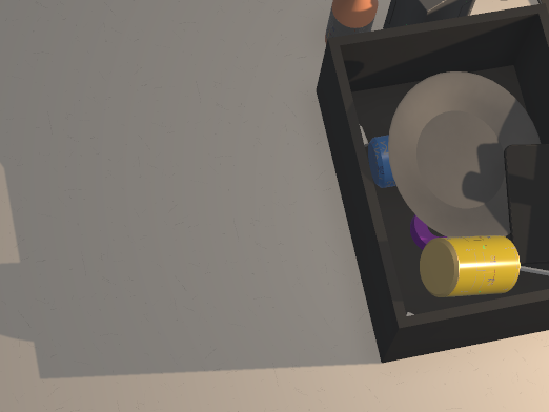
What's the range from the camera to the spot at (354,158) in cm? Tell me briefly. I'd say 219 cm.
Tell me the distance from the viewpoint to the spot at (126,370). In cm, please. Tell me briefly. I'd say 224 cm.
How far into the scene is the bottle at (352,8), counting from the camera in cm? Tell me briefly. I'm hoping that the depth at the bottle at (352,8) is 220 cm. 229 cm or so.
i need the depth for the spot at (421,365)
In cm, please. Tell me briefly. I'd estimate 227 cm.
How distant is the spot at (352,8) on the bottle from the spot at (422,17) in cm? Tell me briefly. About 9 cm.
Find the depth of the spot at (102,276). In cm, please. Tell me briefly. It's 228 cm away.
